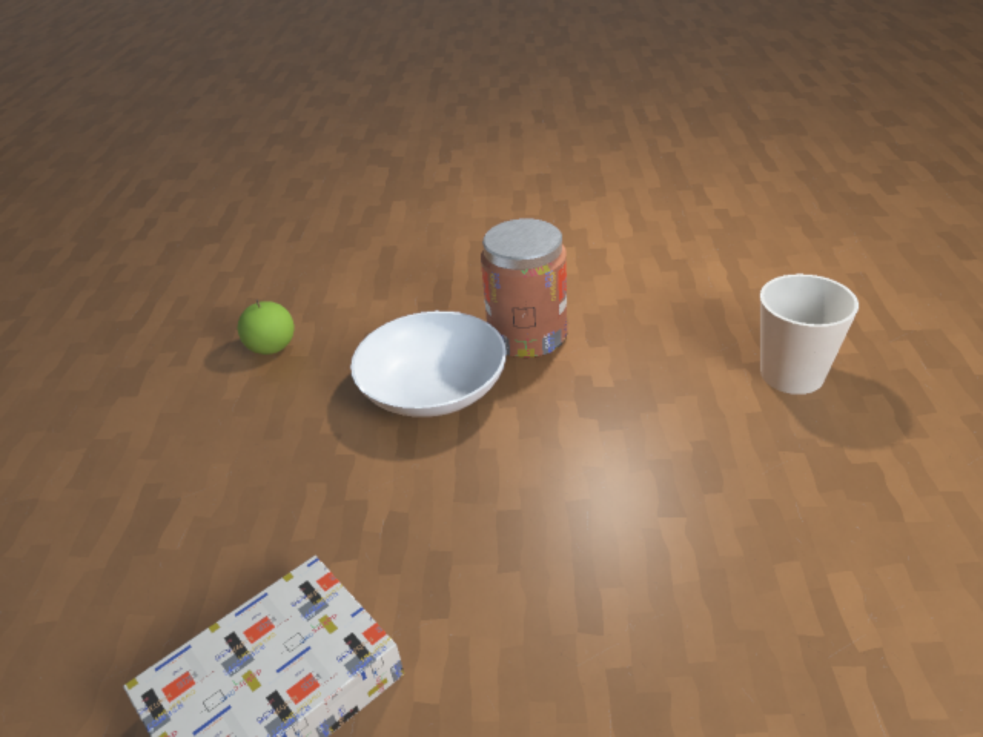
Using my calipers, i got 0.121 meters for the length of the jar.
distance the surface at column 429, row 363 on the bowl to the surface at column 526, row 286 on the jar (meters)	0.121
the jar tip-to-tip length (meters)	0.121
